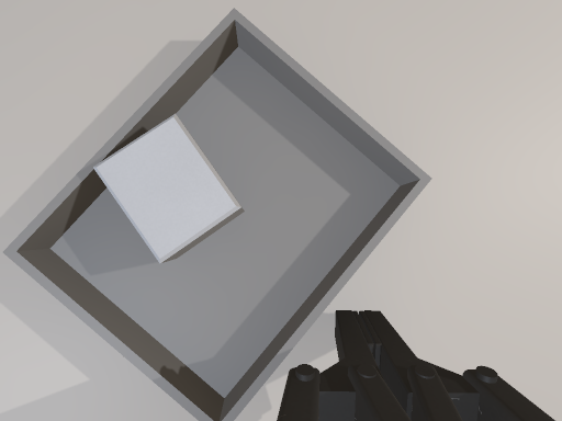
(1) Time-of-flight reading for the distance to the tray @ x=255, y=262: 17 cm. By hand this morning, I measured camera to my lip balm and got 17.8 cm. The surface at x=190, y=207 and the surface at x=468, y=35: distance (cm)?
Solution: 18.6 cm
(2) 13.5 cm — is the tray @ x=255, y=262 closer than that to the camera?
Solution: No
